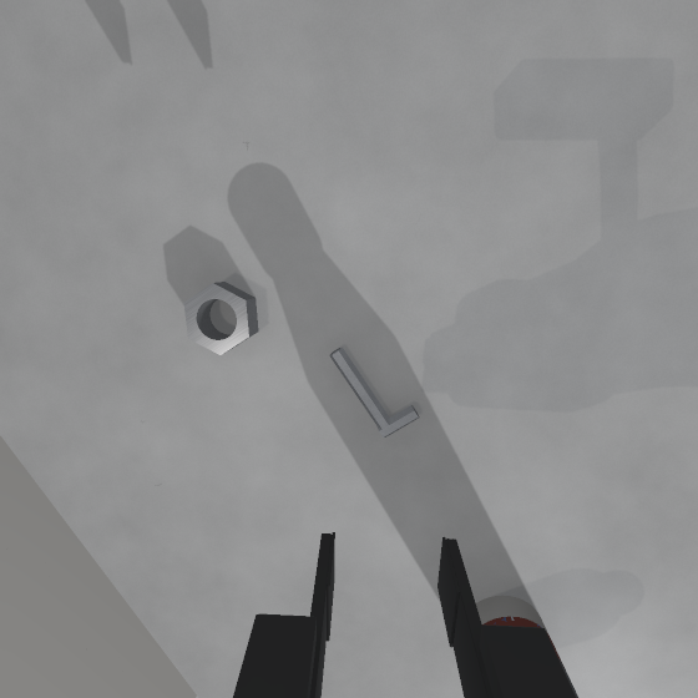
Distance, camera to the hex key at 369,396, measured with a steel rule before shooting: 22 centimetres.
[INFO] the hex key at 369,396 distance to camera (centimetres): 22
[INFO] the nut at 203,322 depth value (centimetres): 21.6
